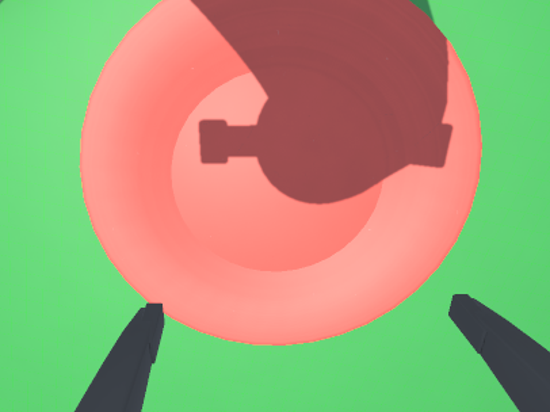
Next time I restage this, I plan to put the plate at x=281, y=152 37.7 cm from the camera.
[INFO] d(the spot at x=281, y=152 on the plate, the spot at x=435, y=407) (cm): 27.3
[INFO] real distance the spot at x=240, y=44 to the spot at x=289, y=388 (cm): 27.6
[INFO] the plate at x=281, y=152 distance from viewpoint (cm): 25
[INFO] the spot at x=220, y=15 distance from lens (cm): 20.6
